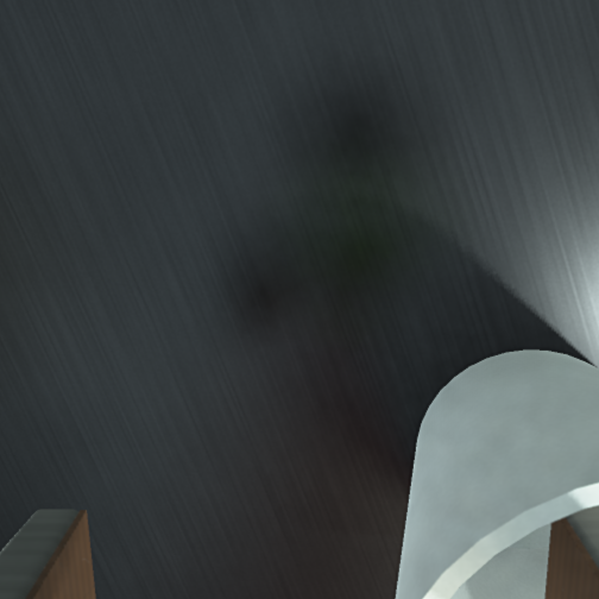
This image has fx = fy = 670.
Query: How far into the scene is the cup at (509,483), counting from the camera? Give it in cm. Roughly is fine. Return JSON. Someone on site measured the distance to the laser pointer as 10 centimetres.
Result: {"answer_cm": 10}
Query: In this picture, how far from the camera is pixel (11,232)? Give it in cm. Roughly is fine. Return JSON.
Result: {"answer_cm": 17}
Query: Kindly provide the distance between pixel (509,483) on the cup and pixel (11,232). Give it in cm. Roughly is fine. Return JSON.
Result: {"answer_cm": 13}
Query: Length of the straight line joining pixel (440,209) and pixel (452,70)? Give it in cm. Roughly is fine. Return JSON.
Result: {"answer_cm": 3}
